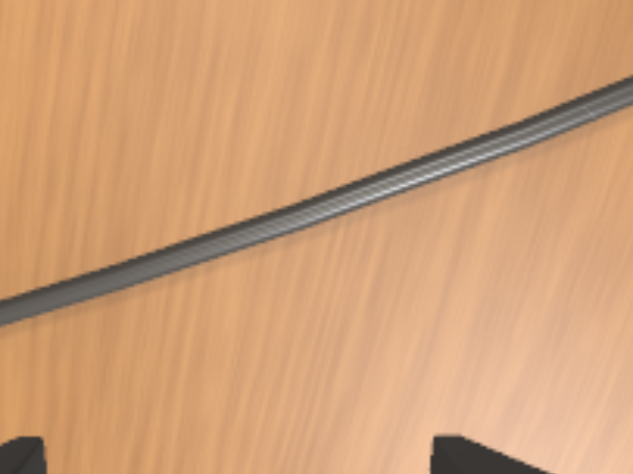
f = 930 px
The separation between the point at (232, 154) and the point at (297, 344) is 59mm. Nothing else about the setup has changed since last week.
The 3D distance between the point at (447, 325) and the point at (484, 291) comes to 15mm.
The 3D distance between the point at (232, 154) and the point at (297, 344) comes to 59mm.
